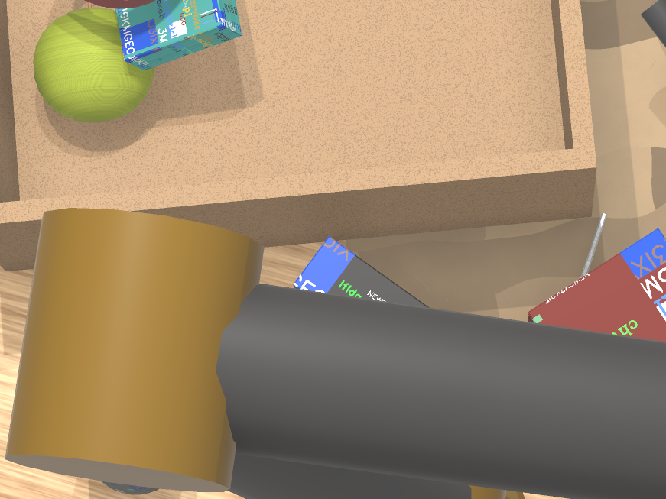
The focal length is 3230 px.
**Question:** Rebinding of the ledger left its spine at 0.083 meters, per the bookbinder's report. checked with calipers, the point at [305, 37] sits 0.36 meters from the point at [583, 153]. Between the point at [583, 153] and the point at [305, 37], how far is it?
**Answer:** 0.36 meters

